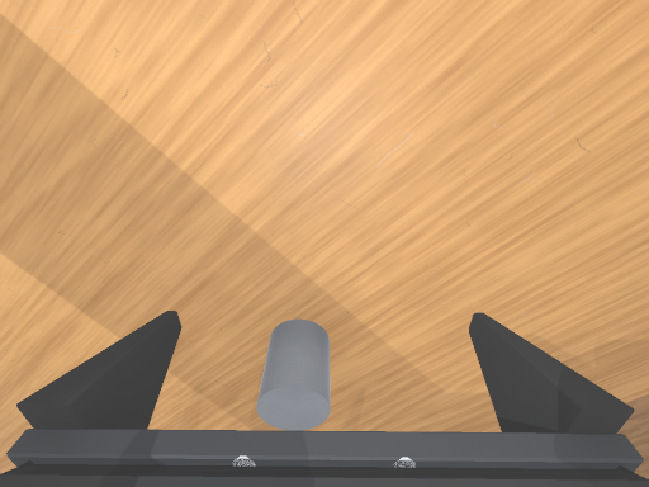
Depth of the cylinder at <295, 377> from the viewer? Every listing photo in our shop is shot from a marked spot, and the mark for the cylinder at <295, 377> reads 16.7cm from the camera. 16.7cm
